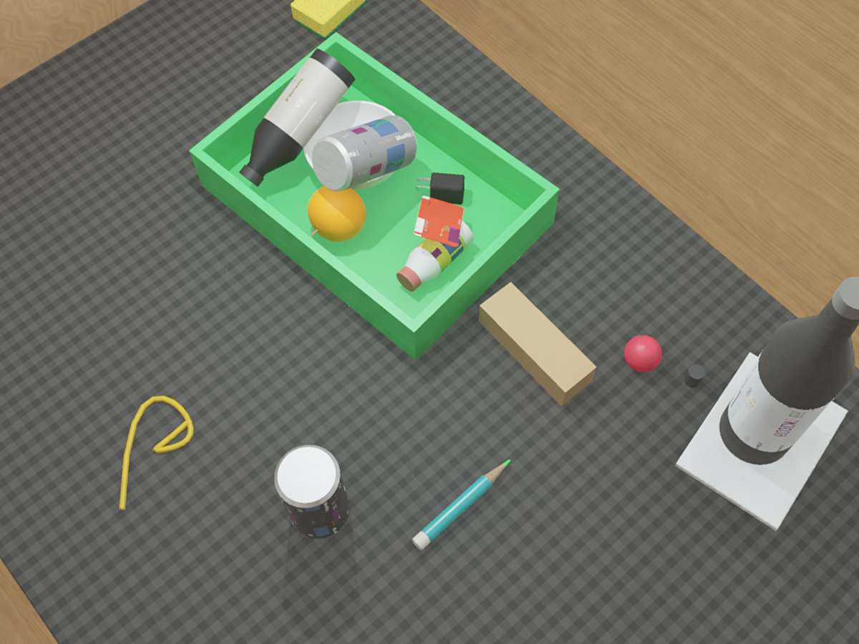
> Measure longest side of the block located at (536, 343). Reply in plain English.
It comes to about 152mm.
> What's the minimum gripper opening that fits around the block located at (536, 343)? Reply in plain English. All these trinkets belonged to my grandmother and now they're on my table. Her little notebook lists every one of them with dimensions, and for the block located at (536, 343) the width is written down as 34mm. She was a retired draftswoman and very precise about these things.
34mm wide.
